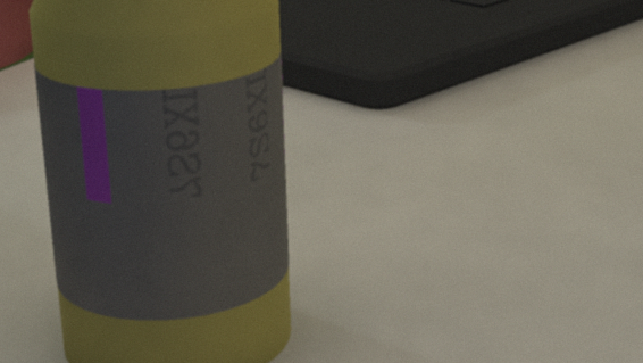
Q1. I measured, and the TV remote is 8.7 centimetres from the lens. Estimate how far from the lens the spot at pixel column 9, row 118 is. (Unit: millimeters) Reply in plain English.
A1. Around 402 mm.

